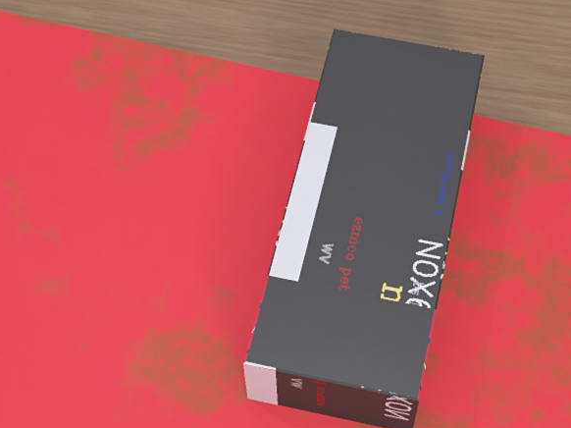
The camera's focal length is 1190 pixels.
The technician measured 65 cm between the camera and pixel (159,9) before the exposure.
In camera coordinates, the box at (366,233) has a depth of 53 cm.
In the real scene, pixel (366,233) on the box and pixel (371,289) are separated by 3 cm, point to point.
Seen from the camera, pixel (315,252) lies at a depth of 52 cm.
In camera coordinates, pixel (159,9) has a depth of 65 cm.
